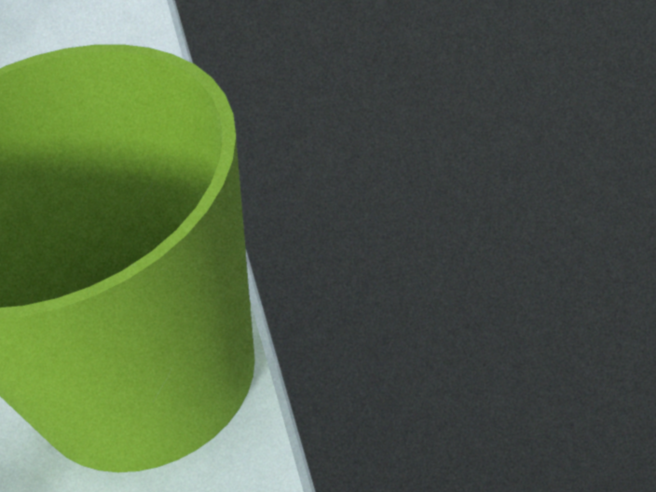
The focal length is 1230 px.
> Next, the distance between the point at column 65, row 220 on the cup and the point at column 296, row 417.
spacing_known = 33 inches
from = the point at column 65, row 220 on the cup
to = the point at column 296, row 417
33 inches.
